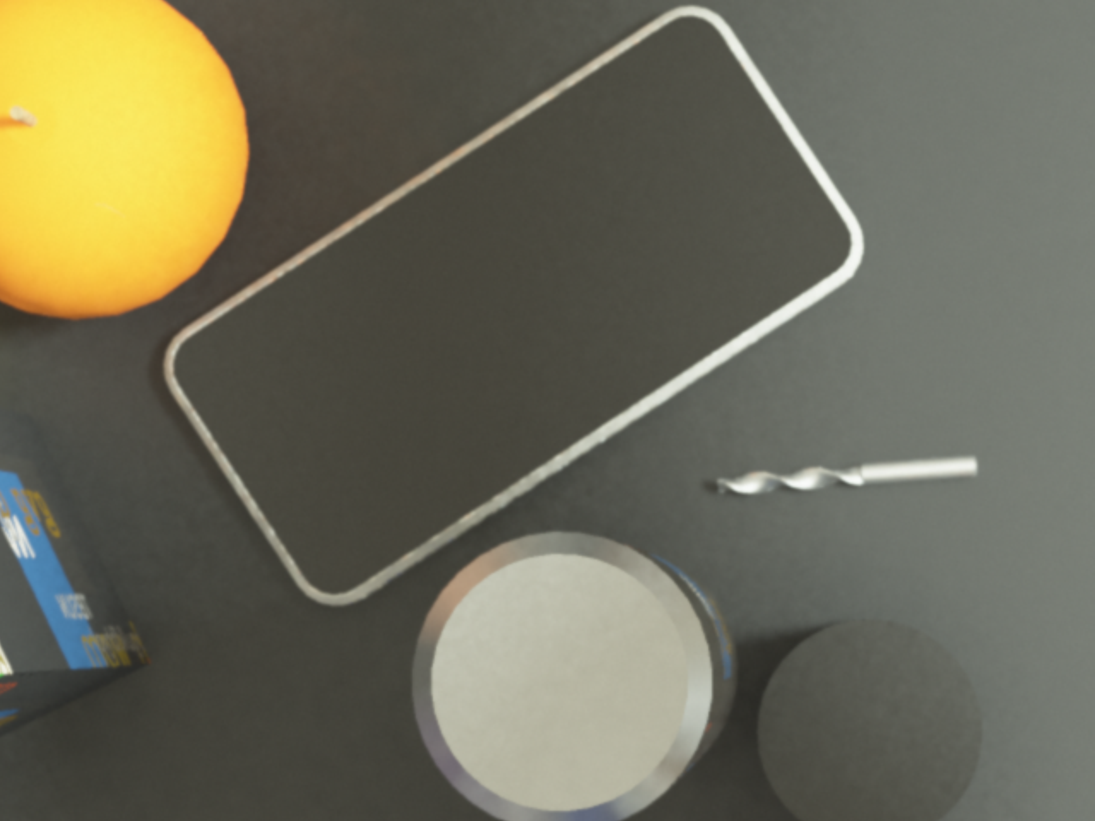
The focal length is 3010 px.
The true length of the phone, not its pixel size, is 0.145 m.
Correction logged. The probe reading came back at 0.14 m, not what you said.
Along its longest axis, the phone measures 0.14 m.
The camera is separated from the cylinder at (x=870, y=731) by 0.599 m.
